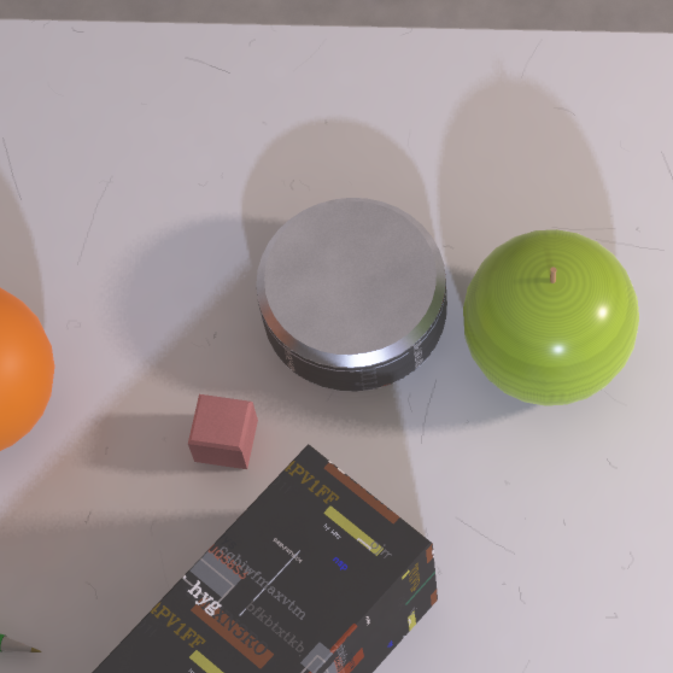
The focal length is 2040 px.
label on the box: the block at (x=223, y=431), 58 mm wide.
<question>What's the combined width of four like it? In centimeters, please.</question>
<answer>23.2cm.</answer>
